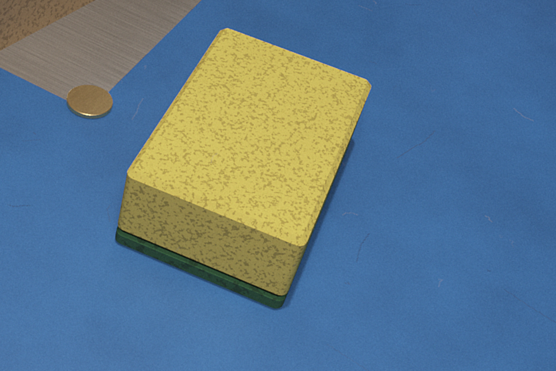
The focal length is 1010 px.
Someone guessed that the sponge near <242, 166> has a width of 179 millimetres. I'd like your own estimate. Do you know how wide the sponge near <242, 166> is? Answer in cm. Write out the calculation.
Depth: about 33.6 cm
Edges: (157, 126), (327, 197)
Size in pixels = sqrt((327 - 157)^2 + (197 - 126)^2) = 184 px
True size = depth * size in pixels / focal length = 33.6 * 184 / 1010 = 6.1 cm
